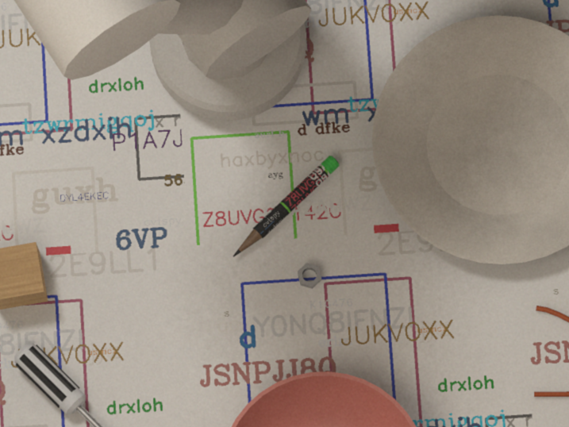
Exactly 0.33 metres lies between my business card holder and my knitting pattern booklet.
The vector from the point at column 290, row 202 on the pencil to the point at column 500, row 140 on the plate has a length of 0.16 metres.
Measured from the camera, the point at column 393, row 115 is 2.7 metres away.
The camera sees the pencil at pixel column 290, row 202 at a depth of 2.69 metres.
